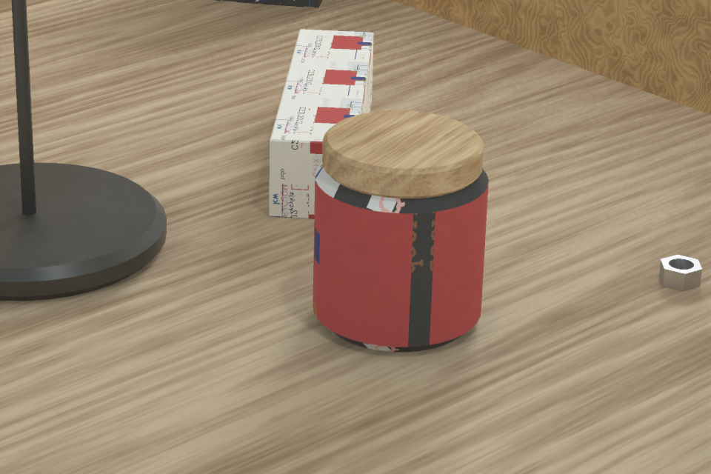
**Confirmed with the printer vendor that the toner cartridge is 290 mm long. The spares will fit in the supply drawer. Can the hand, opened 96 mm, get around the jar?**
Yep

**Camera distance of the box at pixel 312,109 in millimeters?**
1116

